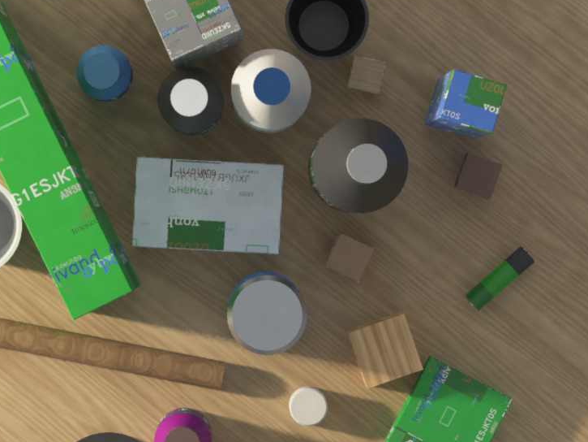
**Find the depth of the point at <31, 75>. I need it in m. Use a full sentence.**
The point at <31, 75> is at a depth of 2.35 meters.

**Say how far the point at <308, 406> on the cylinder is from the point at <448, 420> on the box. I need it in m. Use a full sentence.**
Between the point at <308, 406> on the cylinder and the point at <448, 420> on the box, the distance is 0.12 meters.

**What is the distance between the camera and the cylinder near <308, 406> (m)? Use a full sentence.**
The cylinder near <308, 406> has a depth from the camera of 2.44 meters.

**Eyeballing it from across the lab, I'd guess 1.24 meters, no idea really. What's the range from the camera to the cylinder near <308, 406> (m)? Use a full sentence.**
The camera sees the cylinder near <308, 406> at a depth of 2.44 meters.

